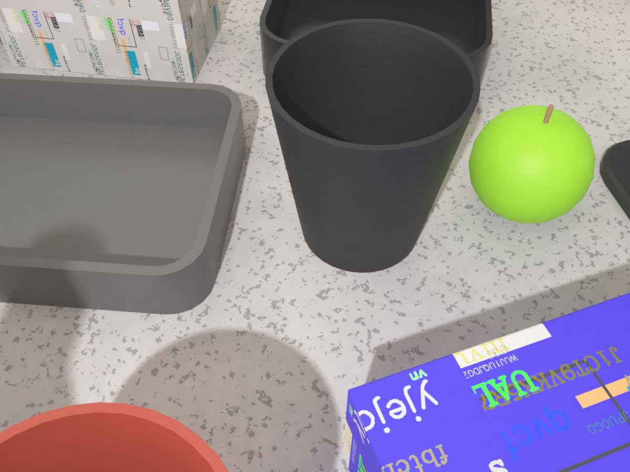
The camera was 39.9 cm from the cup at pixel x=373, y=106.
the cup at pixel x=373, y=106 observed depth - 39.9 cm
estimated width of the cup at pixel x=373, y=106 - 10.3 cm
